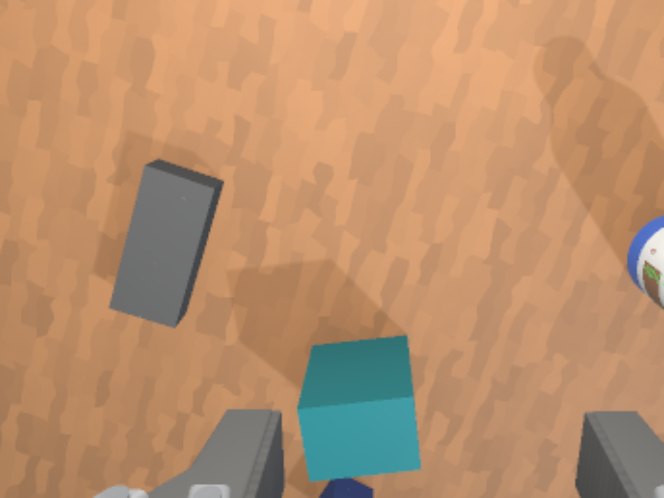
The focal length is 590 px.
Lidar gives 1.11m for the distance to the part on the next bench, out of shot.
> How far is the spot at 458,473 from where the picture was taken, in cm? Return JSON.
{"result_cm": 39.5}
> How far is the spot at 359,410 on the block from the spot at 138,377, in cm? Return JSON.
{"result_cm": 16}
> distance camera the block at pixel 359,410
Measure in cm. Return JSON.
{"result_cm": 30.4}
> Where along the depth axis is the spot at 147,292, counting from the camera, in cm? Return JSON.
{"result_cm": 34.8}
